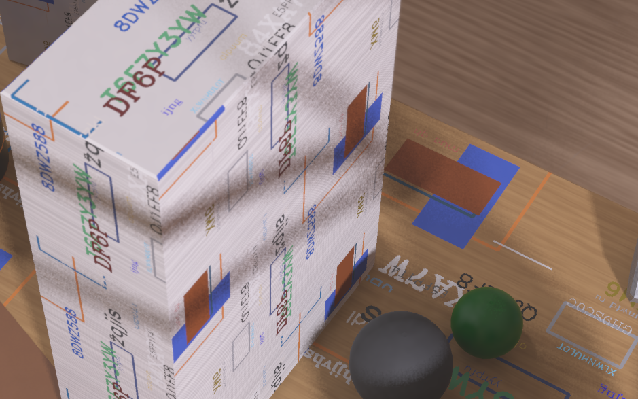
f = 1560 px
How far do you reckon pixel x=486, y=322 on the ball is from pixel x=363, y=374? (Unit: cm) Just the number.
5.9
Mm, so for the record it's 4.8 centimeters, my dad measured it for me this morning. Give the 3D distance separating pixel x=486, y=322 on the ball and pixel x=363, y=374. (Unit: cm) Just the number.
4.8
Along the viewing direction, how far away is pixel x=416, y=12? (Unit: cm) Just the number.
147.7
